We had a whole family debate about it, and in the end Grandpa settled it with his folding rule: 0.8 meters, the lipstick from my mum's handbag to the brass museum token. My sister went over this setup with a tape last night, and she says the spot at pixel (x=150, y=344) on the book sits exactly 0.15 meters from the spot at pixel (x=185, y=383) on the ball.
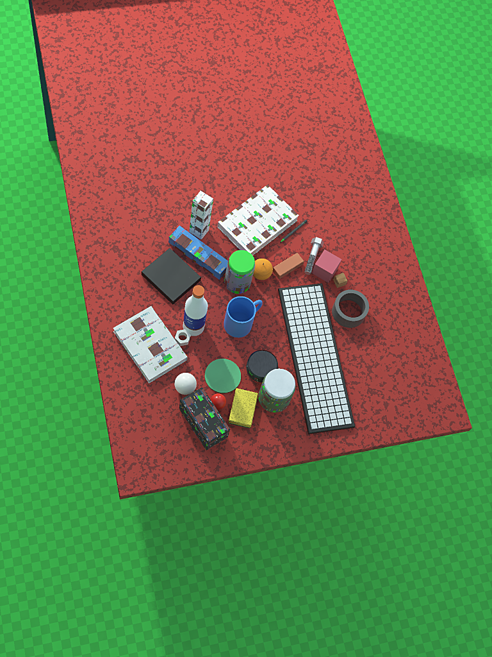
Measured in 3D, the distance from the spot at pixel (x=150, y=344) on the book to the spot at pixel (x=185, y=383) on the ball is 0.15 meters.
